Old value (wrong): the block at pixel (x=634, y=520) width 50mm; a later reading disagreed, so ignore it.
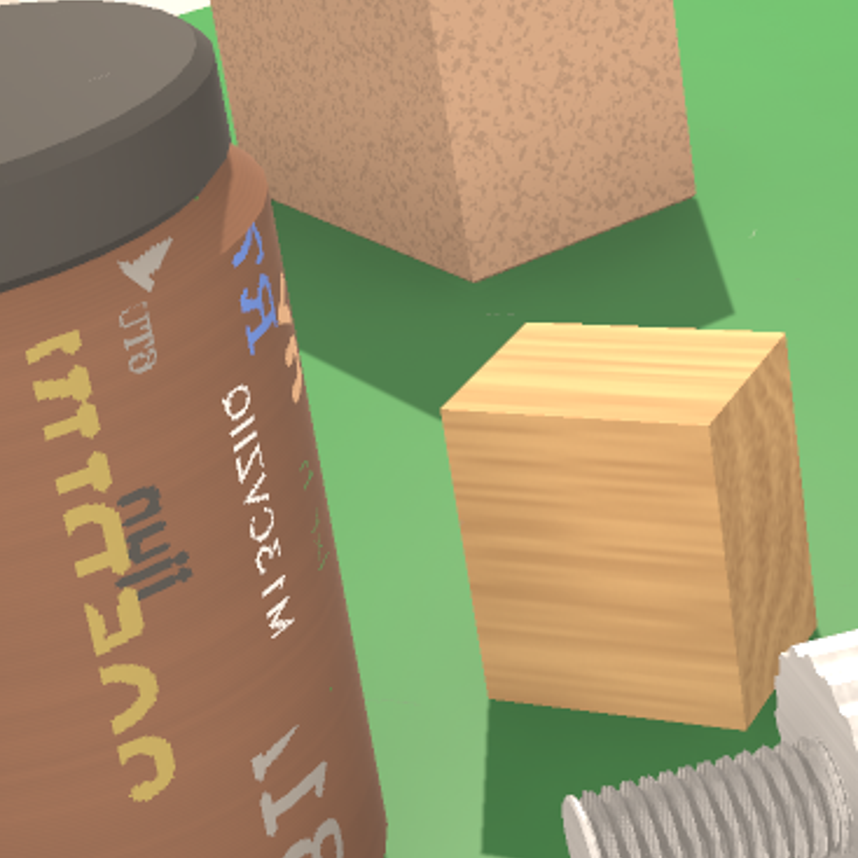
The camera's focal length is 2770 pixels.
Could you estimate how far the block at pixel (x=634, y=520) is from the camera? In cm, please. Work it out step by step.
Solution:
Actual size: about 5.1 cm
Edge pixels: (464, 544), (804, 507)
Size in the image = sqrt((804 - 464)^2 + (544 - 507)^2) = 342 px
Distance = focal length * actual size / size in the image = 2770 * 5.1 / 342 = 41.3 cm
